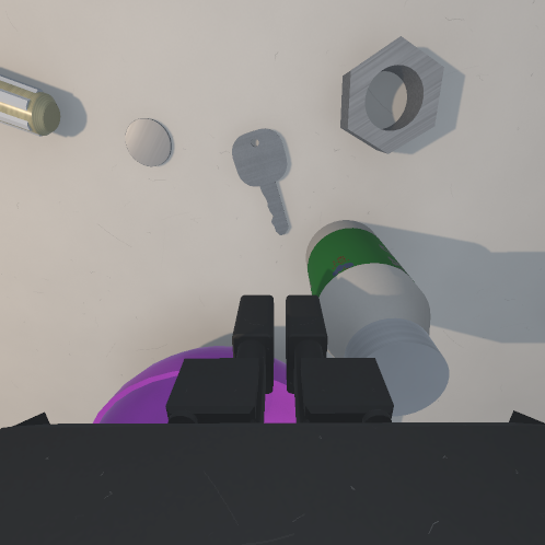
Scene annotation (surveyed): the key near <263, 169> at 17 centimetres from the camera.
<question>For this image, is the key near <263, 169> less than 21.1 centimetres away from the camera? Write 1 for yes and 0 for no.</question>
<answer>1</answer>
